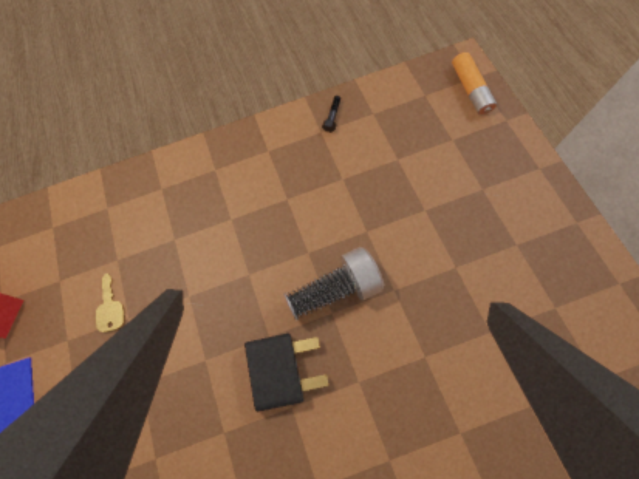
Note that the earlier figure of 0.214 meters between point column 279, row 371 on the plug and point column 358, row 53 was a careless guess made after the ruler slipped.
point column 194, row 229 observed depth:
0.319 meters
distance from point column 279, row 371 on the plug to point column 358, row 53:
1.402 meters
